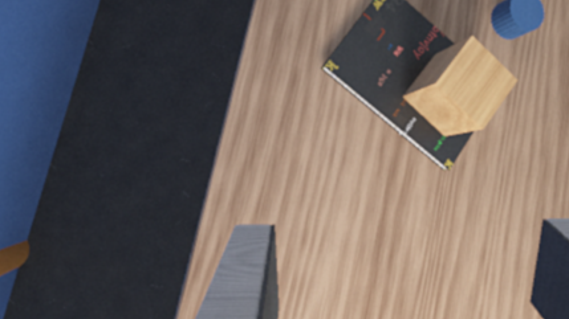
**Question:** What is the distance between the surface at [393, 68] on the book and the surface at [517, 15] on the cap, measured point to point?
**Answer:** 0.152 metres

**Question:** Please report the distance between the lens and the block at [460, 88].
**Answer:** 0.388 metres

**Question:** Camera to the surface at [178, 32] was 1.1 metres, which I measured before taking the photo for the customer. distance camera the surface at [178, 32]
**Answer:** 1.1 metres

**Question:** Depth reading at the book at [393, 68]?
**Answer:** 0.441 metres

